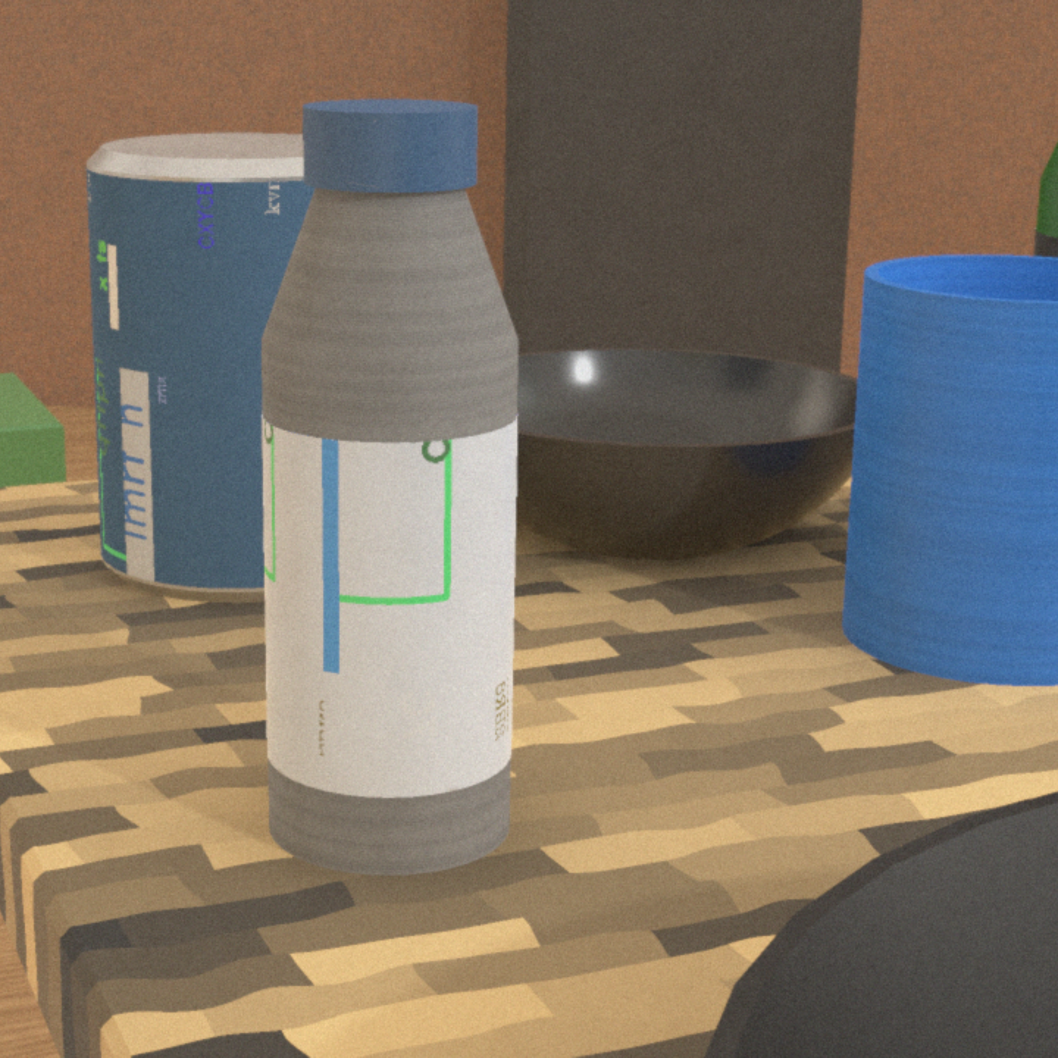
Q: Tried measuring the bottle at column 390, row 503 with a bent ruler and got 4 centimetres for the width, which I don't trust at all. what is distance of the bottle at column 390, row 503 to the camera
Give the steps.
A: Real size: about 4.4 cm
Opposite edges: (263, 487), (515, 487)
Size in the image = 515 - 263 = 252 px
Focal length: about 2100 px
Depth = focal length * real size / size in the image = 2100 * 4.4 / 252 = 36.7 cm
